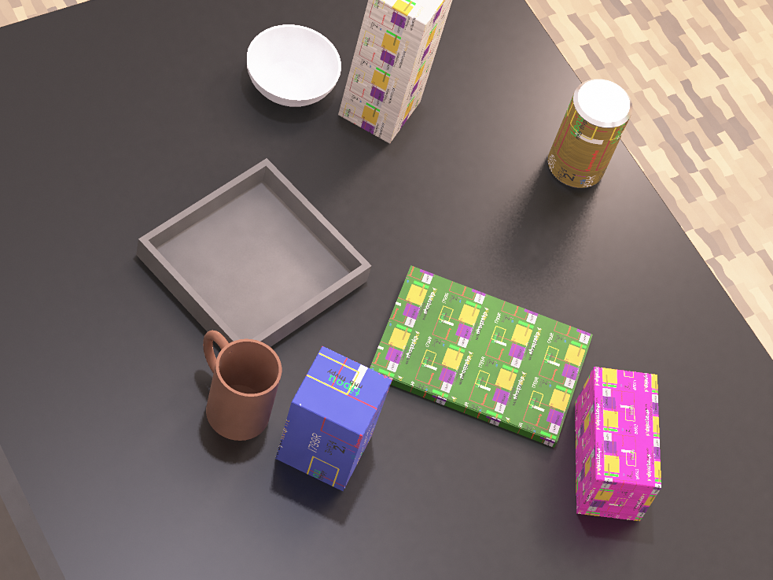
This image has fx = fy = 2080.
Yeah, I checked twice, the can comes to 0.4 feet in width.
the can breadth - 0.4 feet
